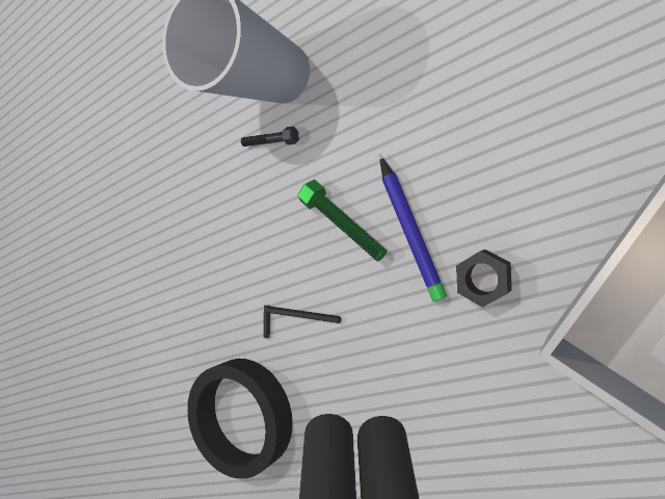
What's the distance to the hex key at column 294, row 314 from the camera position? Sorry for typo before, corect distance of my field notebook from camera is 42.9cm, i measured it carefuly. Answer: 41cm
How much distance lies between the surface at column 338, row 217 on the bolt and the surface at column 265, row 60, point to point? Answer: 12.1cm
